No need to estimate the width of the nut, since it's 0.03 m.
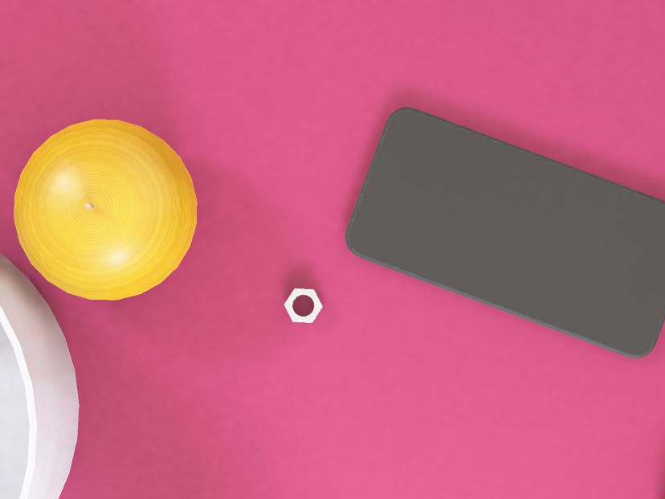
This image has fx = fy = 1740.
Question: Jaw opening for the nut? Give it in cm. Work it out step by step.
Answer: True size ≈ 3.0 cm (your figure)
No estimate is needed, so the answer is 3.0 cm.
